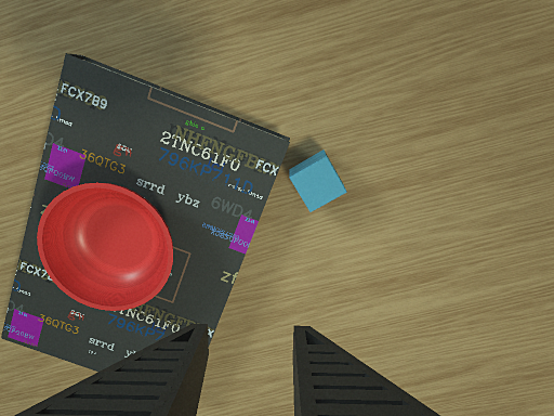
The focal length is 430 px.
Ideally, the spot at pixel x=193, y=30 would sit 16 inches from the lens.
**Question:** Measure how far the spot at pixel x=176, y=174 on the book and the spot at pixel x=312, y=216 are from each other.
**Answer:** approximately 3.7 inches

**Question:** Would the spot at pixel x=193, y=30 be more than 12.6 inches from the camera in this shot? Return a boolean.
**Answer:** false

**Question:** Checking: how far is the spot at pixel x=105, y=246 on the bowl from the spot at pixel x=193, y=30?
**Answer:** approximately 5.7 inches

